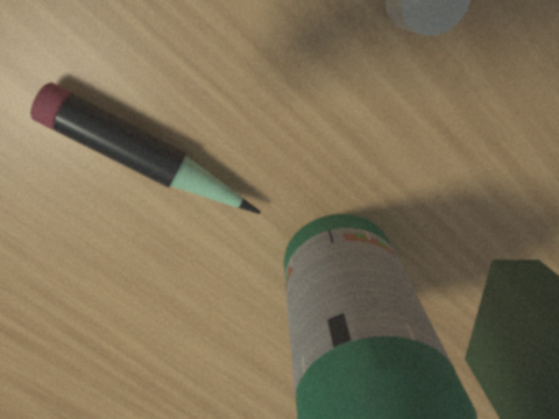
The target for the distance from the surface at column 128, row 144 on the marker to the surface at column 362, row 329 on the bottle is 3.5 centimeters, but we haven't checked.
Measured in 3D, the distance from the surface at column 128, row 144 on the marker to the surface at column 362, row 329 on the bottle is 11.8 centimeters.
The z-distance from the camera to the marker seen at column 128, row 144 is 18.5 centimeters.
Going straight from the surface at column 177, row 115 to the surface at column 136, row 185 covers 4.1 centimeters.
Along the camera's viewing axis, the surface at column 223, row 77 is 19.1 centimeters out.
